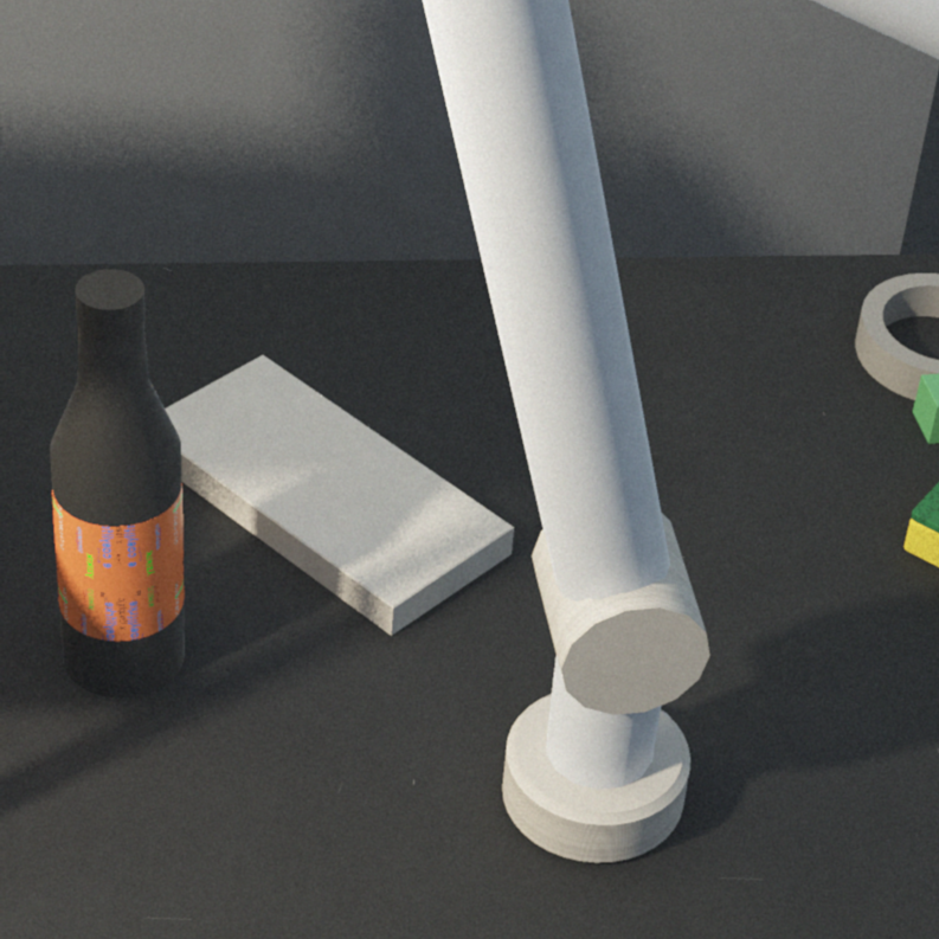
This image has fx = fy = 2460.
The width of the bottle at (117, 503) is 5.9 cm.
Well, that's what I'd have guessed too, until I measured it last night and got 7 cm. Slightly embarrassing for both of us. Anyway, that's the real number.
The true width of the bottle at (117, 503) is 7 cm.
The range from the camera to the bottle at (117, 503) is 136 cm.
